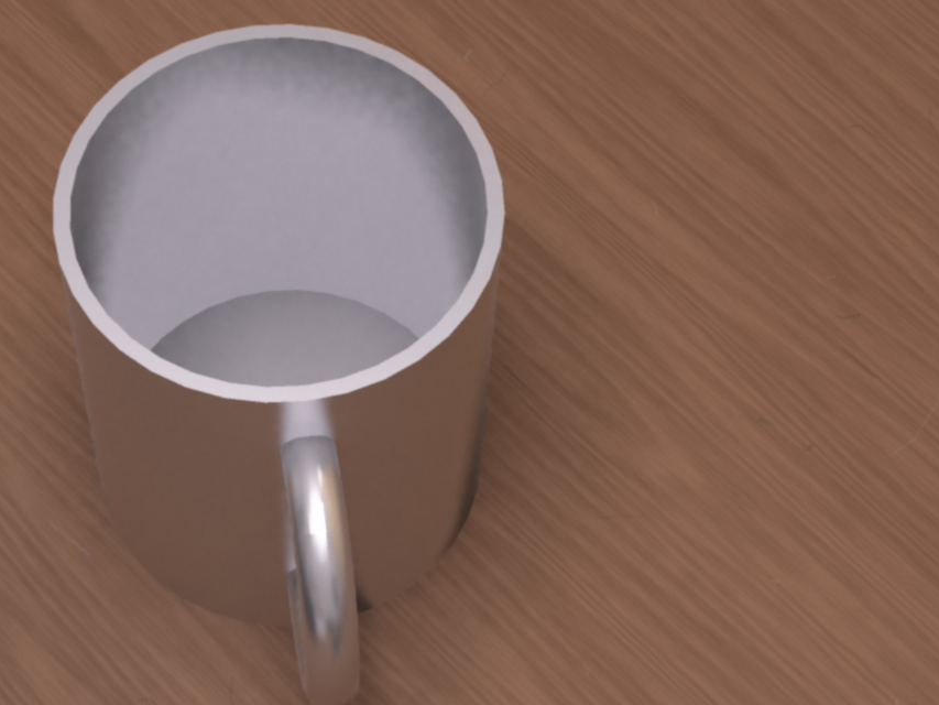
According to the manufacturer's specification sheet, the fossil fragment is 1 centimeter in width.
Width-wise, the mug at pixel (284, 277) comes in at 7.8 centimeters.
